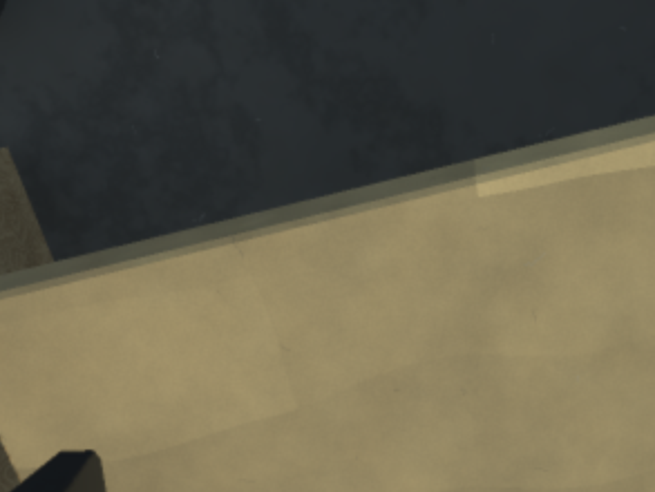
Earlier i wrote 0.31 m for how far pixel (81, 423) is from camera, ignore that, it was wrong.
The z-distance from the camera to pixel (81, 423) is 0.273 m.
